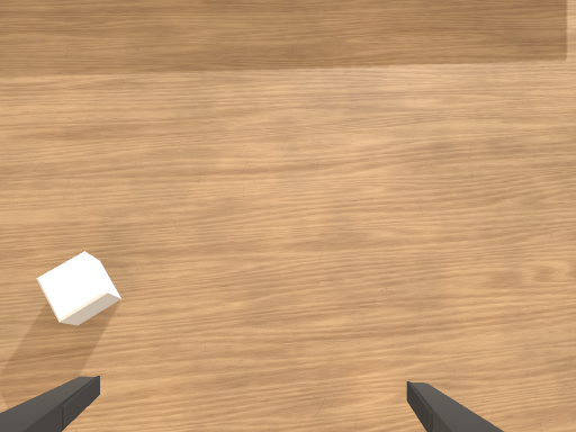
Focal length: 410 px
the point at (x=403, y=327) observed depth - 26 cm.
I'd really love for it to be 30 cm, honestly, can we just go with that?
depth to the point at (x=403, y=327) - 26 cm.
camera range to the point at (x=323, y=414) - 24 cm.
